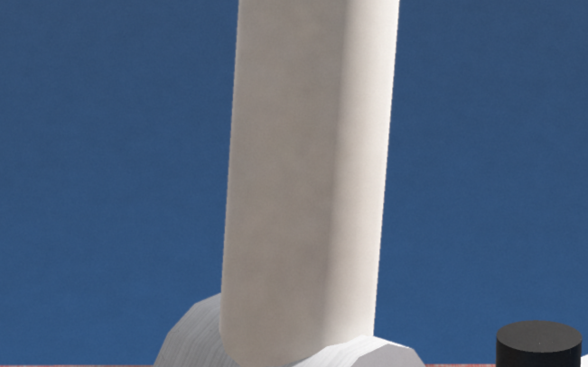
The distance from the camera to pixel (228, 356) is 1.34 meters.
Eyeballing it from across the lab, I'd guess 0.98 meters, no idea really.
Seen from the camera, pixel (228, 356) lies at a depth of 1.34 meters.
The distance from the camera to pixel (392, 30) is 1.3 meters.
